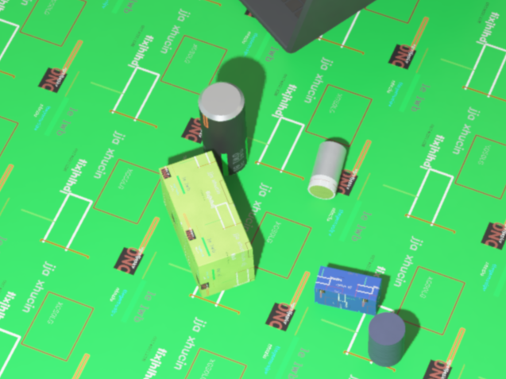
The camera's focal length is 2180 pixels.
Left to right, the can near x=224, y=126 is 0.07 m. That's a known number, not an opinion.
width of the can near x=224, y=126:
0.07 m
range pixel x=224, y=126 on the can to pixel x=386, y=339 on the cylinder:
0.42 m
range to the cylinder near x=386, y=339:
3.32 m
